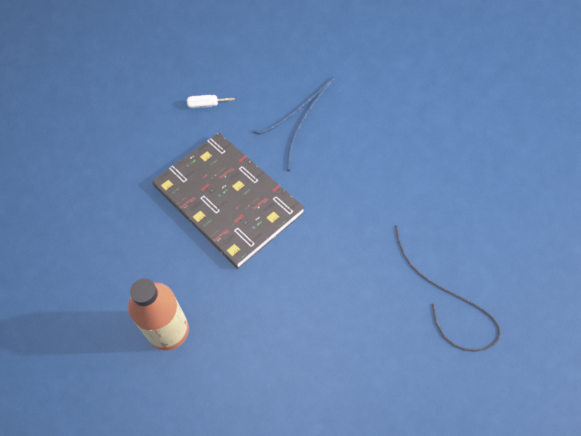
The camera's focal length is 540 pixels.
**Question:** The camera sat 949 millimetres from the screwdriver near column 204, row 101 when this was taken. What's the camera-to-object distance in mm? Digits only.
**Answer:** 949

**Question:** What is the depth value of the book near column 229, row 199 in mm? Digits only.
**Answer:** 850

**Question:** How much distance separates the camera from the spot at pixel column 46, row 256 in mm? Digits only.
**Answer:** 820

